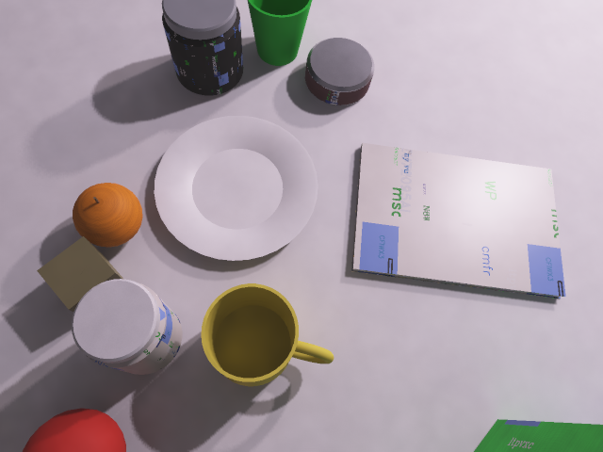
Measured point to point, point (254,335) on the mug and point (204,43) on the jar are 31.2 cm apart.
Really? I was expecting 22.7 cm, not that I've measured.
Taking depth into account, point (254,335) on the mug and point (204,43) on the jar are 31.2 cm apart.
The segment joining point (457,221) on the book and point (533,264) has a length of 9.4 cm.
